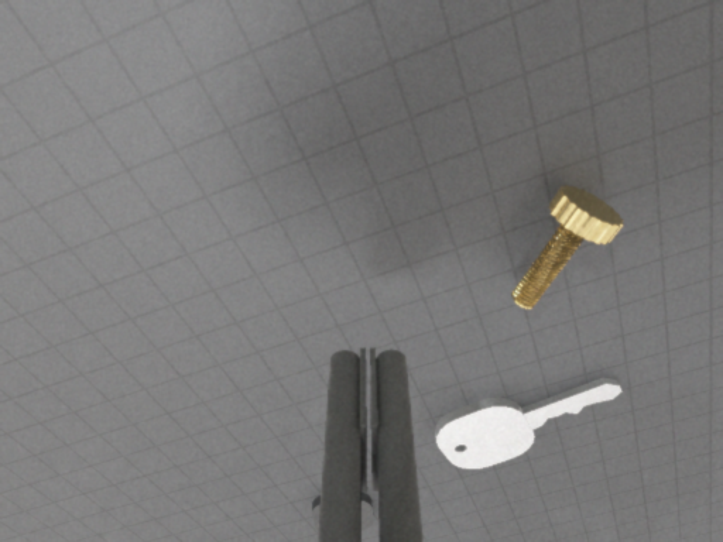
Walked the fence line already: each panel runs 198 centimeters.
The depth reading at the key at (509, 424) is 16 centimeters.
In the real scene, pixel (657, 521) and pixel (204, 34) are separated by 22 centimeters, point to point.
